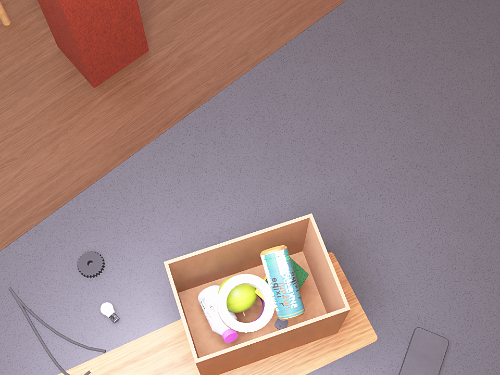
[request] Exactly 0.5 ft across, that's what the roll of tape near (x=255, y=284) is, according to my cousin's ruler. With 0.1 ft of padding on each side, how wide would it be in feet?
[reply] 0.7 ft
